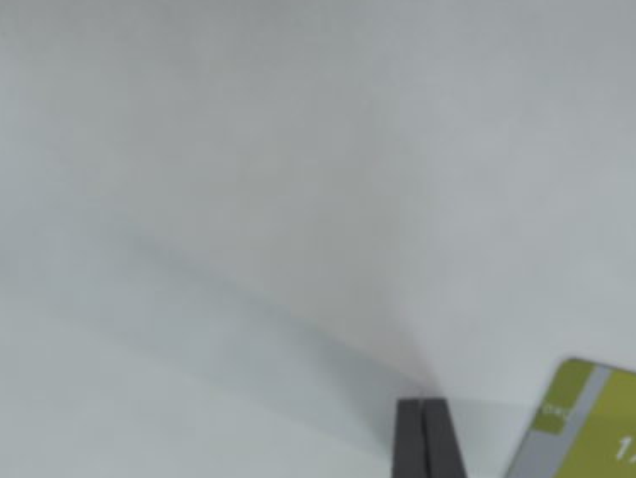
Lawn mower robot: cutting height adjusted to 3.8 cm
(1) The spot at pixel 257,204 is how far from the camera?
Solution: 8.5 cm.
